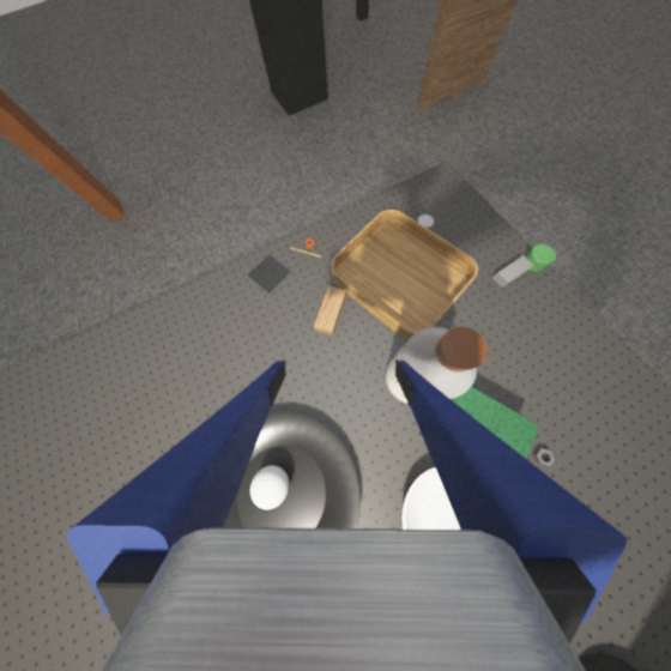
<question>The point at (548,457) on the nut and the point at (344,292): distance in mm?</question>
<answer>308</answer>
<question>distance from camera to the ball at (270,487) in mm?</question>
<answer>247</answer>
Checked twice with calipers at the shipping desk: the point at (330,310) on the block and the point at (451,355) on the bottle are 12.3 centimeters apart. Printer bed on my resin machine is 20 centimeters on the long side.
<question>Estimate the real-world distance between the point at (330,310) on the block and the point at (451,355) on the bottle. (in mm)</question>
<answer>123</answer>
